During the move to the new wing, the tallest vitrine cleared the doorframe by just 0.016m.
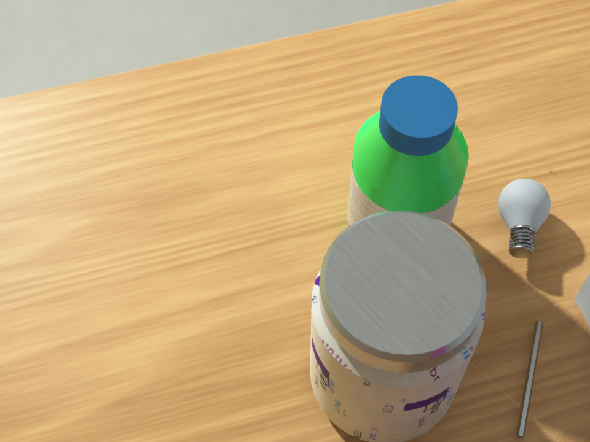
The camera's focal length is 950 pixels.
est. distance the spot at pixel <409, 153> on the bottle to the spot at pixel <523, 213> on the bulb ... 0.098m
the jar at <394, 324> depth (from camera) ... 0.334m
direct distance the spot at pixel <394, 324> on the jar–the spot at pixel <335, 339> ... 0.023m
